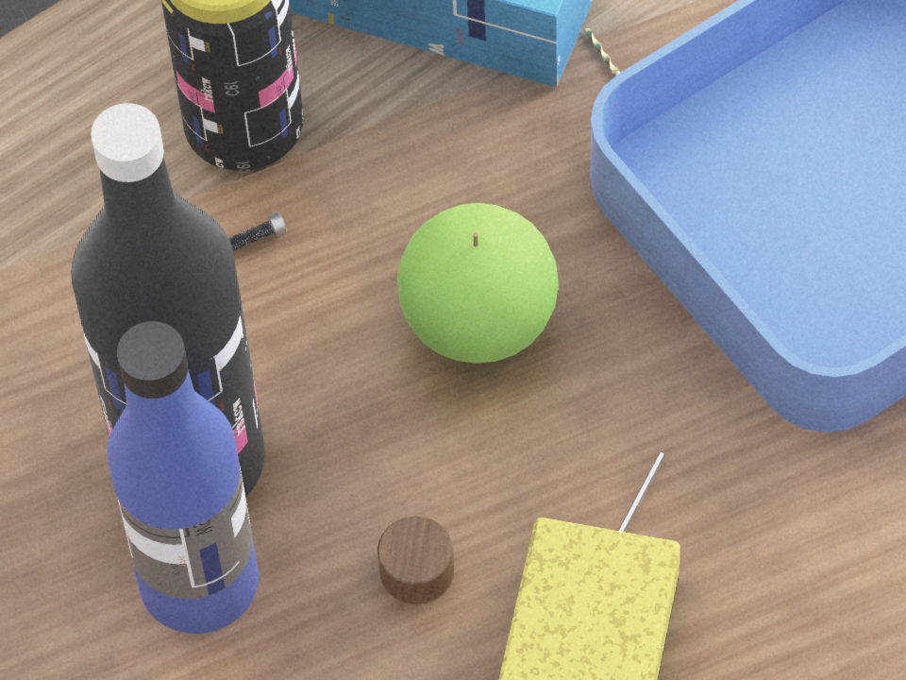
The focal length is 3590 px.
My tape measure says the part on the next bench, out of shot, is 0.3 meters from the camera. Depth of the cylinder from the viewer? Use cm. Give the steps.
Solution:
True size ≈ 3.7 cm
Endpoints: (378, 560), (453, 560)
Size in pixels = 453 - 378 = 75 px
Depth = focal length * true size / size in pixels = 3590 * 3.7 / 75 = 177.1 cm
